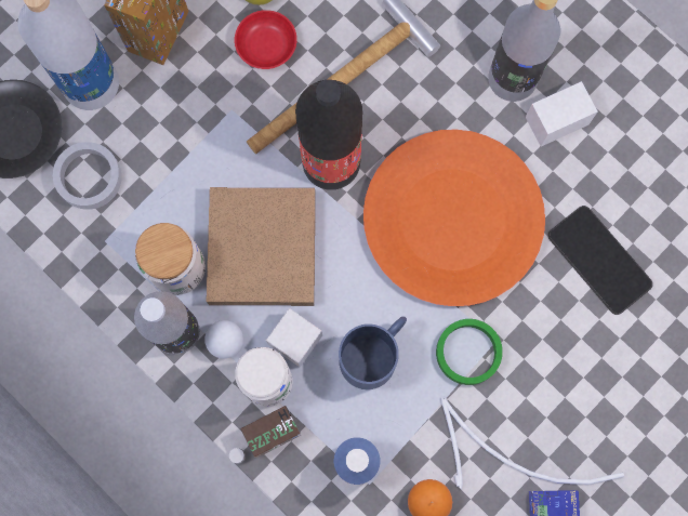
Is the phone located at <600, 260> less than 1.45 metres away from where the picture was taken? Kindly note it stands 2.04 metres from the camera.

No

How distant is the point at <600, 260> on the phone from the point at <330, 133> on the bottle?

0.6 metres

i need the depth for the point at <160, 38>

2.05 metres

